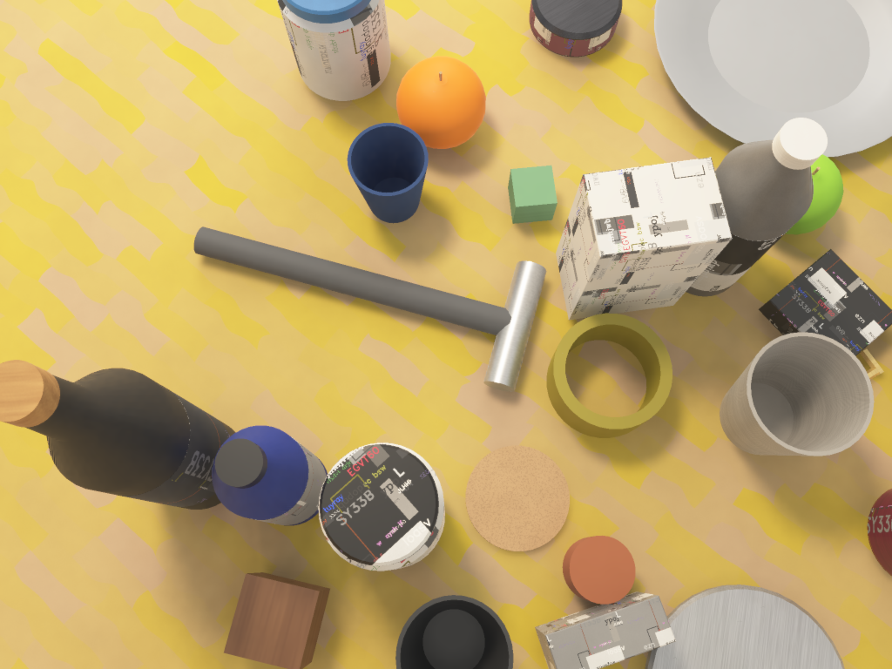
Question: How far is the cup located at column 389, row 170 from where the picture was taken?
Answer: 0.73m.

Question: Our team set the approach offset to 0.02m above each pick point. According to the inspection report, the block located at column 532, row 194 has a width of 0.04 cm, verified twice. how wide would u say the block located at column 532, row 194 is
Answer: Roughly 0.04m. The 0.04 cm figure must have the wrong number or unit.

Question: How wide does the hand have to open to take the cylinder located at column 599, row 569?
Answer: 0.05m.

